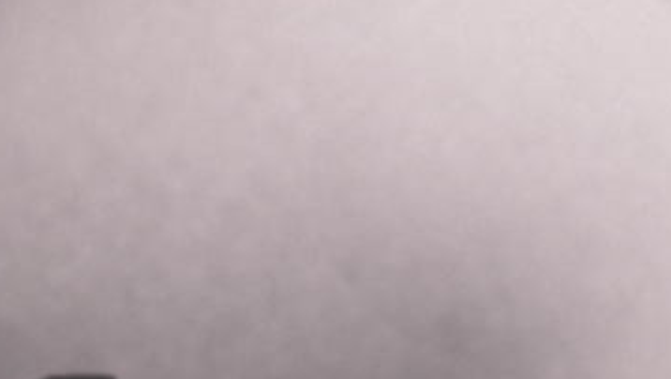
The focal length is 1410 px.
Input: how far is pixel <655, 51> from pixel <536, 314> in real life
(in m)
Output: It comes to 0.043 m.
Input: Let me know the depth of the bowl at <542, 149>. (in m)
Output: I'd estimate 0.186 m.
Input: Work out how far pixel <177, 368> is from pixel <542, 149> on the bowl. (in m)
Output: Estimated: 0.057 m.
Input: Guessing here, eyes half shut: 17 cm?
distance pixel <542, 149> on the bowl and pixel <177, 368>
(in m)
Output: About 0.057 m, straight-line.
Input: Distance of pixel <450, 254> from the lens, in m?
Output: Approximately 0.195 m.
